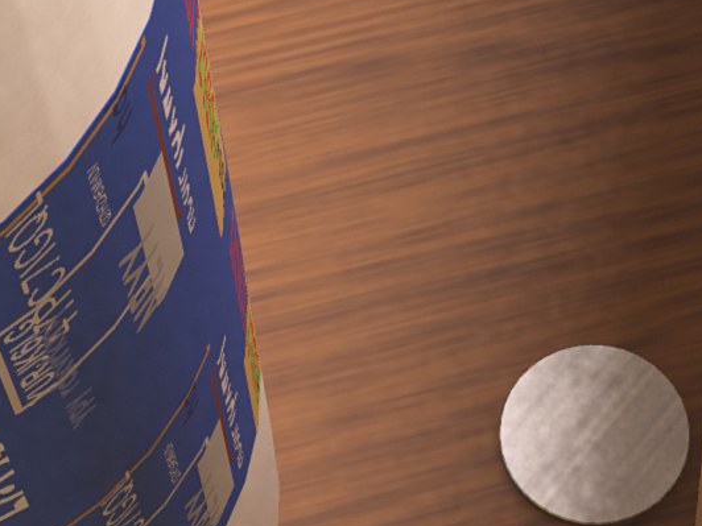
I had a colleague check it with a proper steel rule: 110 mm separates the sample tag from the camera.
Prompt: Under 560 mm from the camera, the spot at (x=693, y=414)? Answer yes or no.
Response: Yes.

